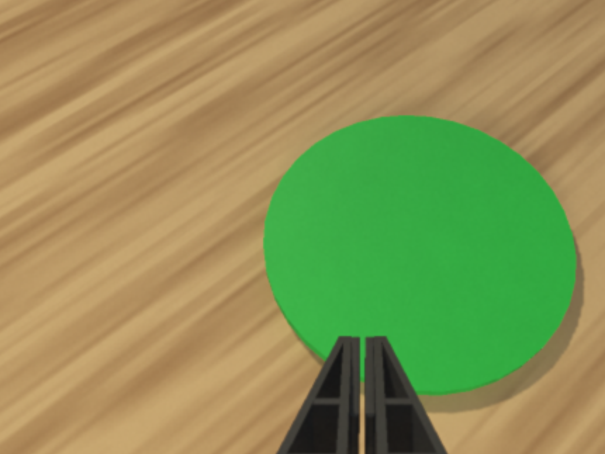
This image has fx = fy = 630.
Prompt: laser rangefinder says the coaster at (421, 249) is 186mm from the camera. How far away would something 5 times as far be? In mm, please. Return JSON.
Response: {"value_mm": 930}

